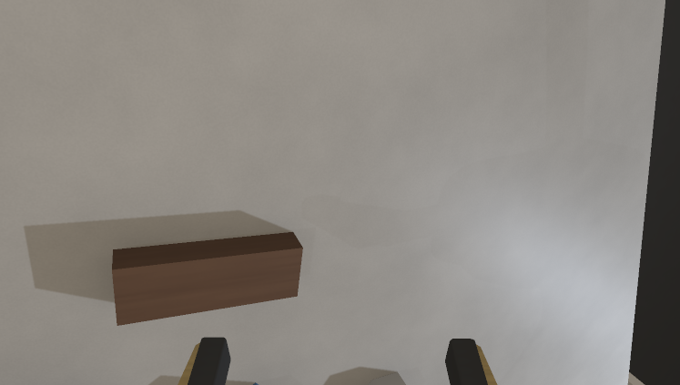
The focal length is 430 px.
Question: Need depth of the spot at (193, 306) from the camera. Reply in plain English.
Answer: Maybe 174 millimetres.

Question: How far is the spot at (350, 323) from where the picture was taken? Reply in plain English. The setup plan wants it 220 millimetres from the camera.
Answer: Estimated at 236 millimetres.

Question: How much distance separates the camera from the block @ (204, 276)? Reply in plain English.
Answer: The block @ (204, 276) sits about 170 millimetres away.

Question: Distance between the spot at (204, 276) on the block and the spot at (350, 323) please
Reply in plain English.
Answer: I get 96 millimetres.

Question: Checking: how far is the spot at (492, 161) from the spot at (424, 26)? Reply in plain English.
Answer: Looks like 85 millimetres.

